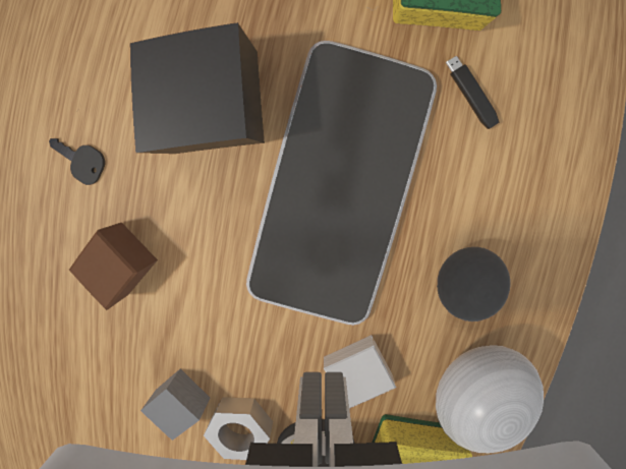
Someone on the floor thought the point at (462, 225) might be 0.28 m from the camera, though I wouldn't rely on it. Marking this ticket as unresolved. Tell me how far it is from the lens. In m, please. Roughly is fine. 0.25
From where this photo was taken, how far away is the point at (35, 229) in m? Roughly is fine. 0.26
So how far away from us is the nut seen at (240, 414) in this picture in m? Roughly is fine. 0.25
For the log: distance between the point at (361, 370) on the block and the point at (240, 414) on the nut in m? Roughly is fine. 0.08
